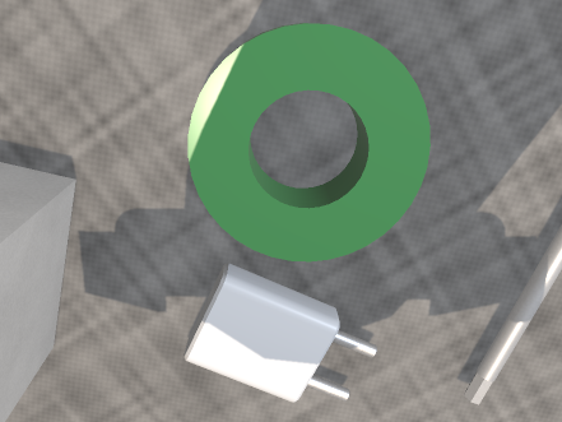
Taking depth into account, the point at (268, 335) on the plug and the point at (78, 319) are 2.6 inches apart.
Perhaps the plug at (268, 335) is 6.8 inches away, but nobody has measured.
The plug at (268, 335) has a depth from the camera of 6.7 inches.
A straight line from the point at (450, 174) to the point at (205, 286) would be 3.3 inches long.
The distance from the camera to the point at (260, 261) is 7 inches.
